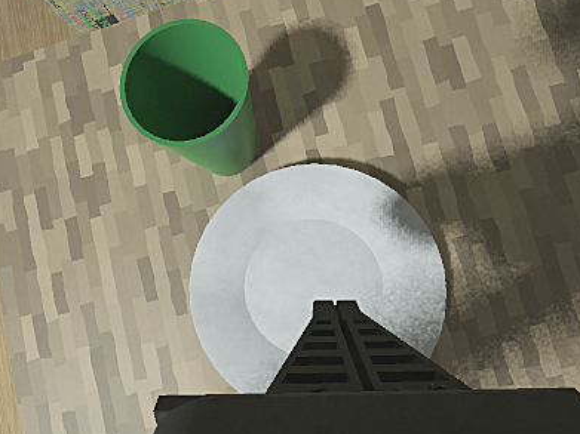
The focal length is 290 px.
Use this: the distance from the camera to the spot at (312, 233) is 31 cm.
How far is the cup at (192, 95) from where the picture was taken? approx. 28.5 cm
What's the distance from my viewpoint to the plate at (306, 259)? approx. 30.6 cm
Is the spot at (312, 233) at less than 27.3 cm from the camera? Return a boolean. false
